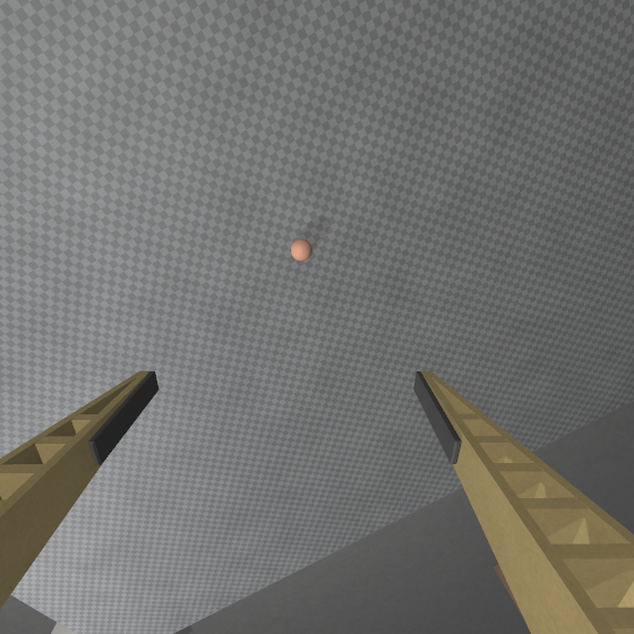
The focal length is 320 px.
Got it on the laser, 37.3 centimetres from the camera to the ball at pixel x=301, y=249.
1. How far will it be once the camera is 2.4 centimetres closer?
34.9 centimetres
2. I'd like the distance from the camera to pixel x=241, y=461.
About 50 centimetres
